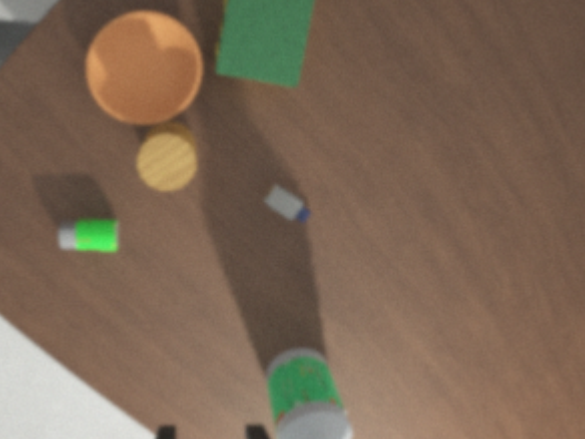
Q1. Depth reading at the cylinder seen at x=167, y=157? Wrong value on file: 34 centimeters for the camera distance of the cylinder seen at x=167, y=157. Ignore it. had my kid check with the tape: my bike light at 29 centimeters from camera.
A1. 37.2 centimeters

